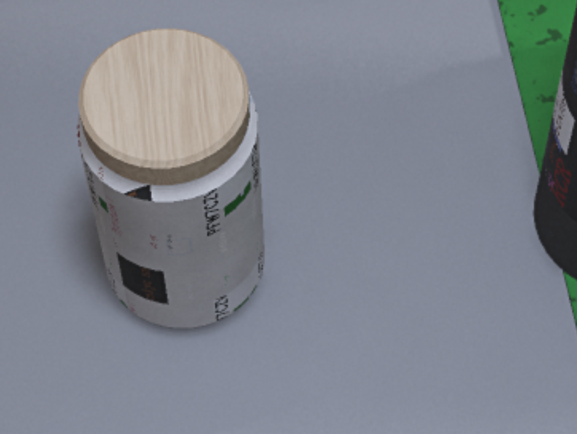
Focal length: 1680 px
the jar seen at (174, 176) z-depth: 23.3 inches
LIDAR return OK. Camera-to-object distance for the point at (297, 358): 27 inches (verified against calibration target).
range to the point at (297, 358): 27 inches
